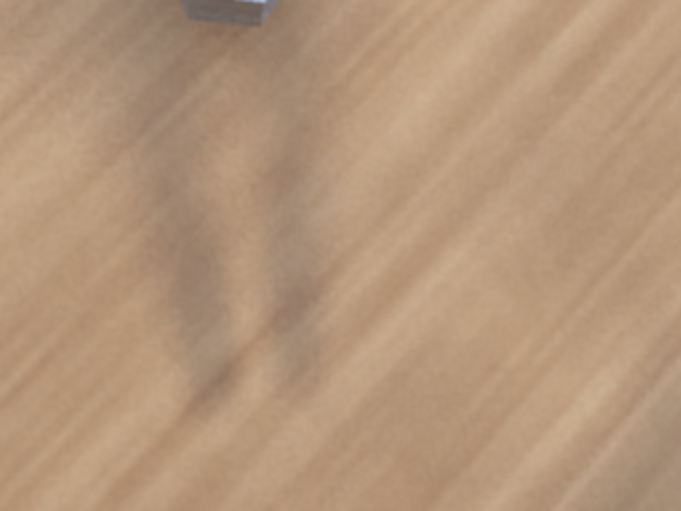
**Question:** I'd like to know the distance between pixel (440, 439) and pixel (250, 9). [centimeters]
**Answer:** Around 6 cm.

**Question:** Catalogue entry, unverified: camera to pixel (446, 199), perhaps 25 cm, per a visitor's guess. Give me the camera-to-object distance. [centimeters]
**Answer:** It's roughly 15 cm from the lens.

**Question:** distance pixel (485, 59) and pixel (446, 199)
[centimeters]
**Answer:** They're about 2 cm apart.

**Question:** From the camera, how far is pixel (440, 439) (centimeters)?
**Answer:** The depth is 15 cm.

